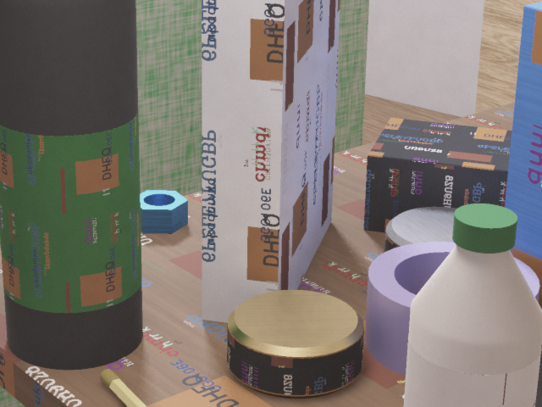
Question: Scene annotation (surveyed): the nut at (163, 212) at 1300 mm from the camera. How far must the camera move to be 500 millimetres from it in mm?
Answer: That comes to 800 millimetres.

